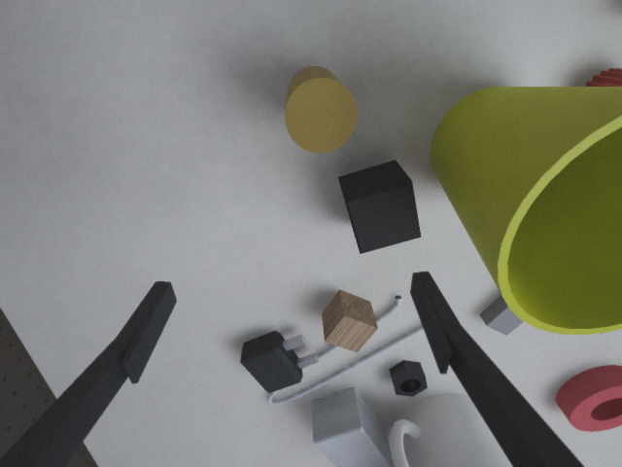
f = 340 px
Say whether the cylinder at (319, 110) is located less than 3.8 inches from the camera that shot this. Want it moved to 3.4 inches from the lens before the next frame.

no

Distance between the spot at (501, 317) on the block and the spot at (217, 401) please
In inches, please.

About 9.2 inches apart.

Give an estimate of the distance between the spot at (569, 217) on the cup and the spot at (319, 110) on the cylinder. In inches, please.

Roughly 5 inches in a straight line.

